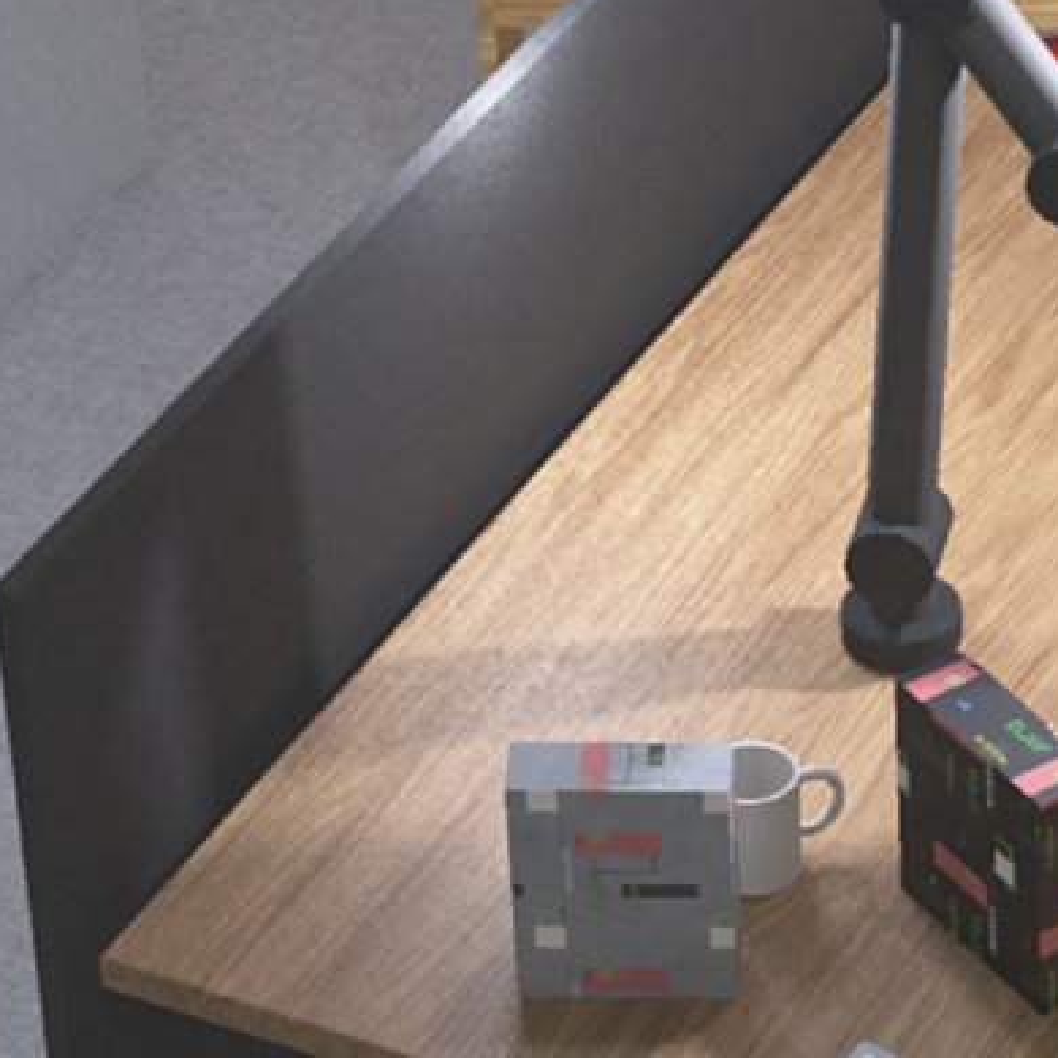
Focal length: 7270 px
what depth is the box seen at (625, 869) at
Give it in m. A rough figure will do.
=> 5.1
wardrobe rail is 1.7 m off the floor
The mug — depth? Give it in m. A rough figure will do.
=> 5.3
